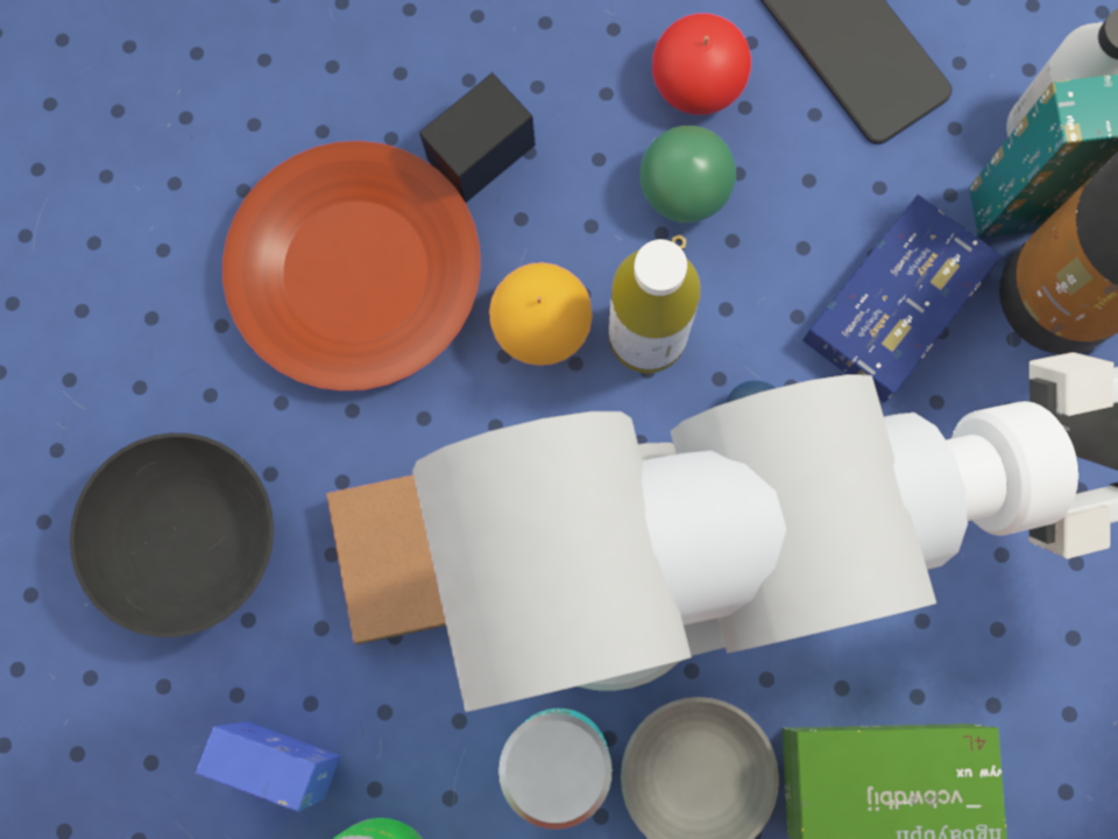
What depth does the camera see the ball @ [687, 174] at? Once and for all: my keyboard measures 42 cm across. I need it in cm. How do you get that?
Real span: about 6.4 cm
Edge pixels: (641, 174), (735, 174)
Span in pixels = 735 - 641 = 94 px
Focal length: about 1380 px
Distance = focal length * real span / span in pixels = 1380 * 6.4 / 94 = 94.0 cm
